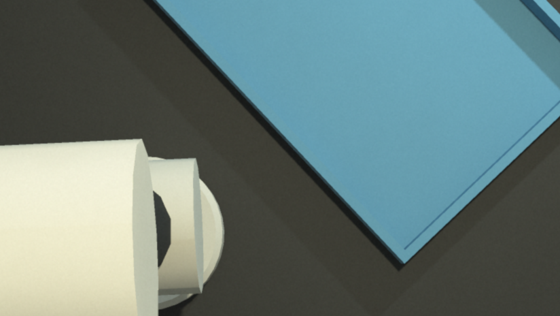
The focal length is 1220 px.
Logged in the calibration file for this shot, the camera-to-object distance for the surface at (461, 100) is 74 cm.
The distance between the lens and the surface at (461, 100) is 74 cm.
